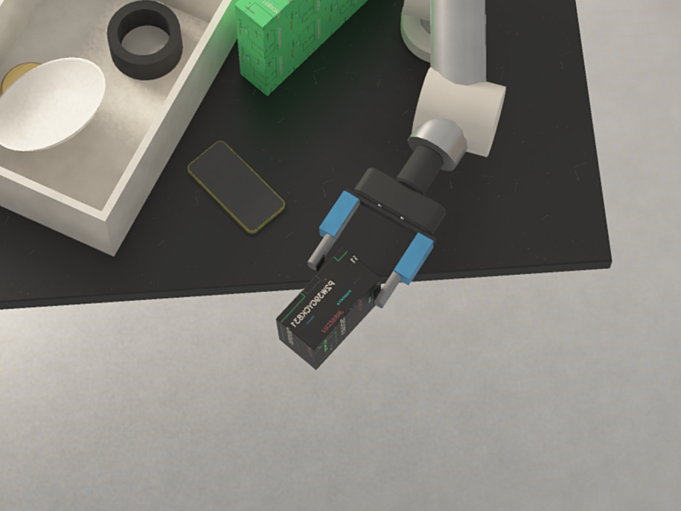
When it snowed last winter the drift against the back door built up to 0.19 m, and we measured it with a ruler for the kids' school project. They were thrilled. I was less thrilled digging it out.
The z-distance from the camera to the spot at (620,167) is 3.74 m.
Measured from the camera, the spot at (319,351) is 2.45 m away.
